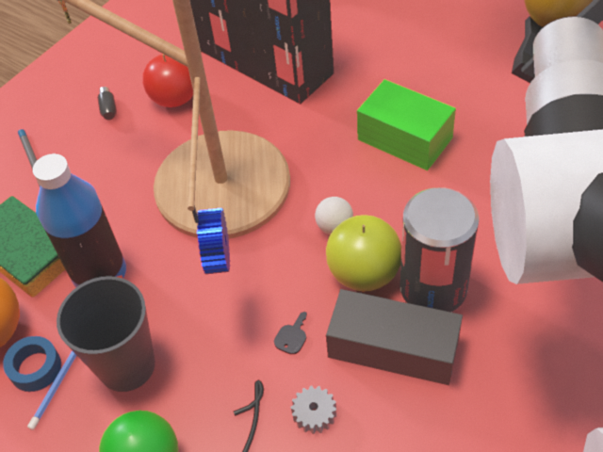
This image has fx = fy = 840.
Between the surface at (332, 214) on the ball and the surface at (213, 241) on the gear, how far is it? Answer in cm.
Going straight from the surface at (213, 241) on the gear to the surface at (332, 214) on the ball covers 18.4 cm.

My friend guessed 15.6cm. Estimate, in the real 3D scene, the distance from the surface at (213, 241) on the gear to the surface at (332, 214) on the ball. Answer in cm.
The straight-line distance between the surface at (213, 241) on the gear and the surface at (332, 214) on the ball is 18.4 cm.

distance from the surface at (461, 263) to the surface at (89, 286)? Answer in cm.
Between the surface at (461, 263) and the surface at (89, 286), the distance is 33.2 cm.

